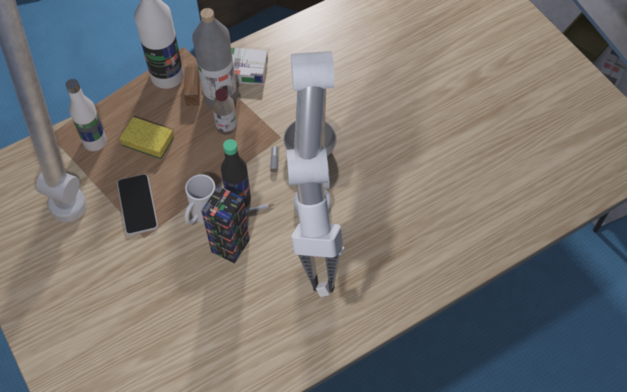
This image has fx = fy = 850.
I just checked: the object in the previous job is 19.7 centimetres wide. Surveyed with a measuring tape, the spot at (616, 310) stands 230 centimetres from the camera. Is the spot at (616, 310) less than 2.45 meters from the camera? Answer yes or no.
Yes
